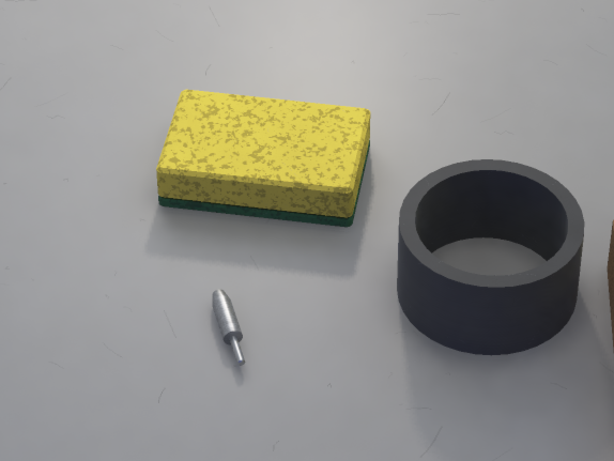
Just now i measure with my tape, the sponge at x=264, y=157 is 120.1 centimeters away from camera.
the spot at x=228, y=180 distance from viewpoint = 119.2 centimeters
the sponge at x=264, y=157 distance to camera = 120.1 centimeters
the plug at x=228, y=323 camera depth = 113.8 centimeters
